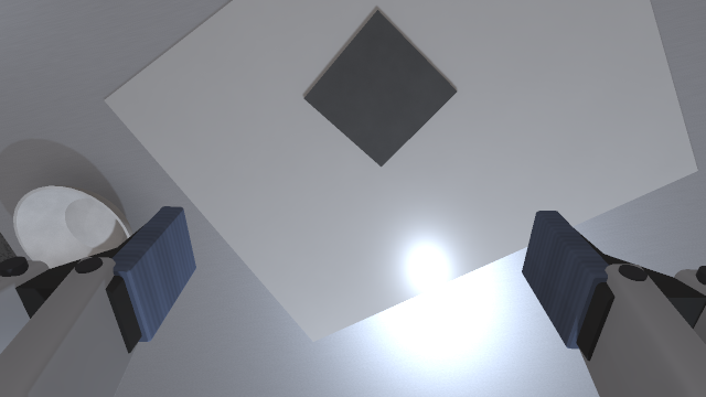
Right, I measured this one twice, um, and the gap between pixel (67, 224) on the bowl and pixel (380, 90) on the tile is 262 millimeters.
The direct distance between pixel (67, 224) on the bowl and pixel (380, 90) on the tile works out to 262 millimeters.
